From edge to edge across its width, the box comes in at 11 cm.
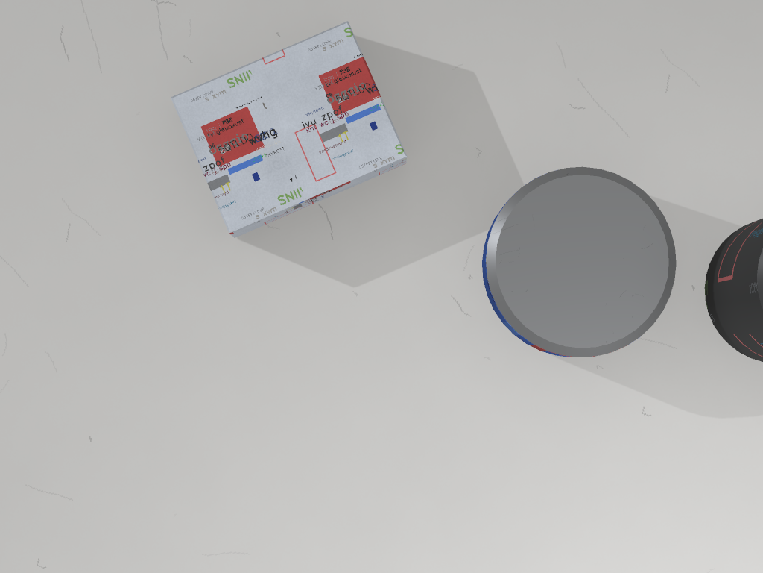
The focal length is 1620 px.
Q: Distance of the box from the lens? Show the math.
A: Real span = 11.0 cm (your figure)
Edge pixels: (201, 168), (378, 91)
Span in pixels = sqrt((378 - 201)^2 + (168 - 91)^2) = 193 px
Depth = focal length * real span / span in pixels = 1620 * 11.0 / 193 = 92.3 cm
